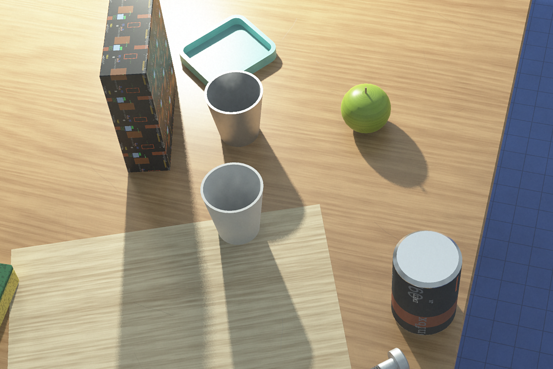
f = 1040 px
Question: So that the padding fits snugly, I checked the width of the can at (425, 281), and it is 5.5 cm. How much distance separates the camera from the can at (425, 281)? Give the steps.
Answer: Physical size ≈ 5.5 cm (given)
Endpoints: (392, 281), (459, 284)
Size in pixels = √((459 - 392)² + (284 - 281)²) = 67 px
Depth = focal length × physical size / size in pixels = 1040 × 5.5 / 67 = 85.4 cm
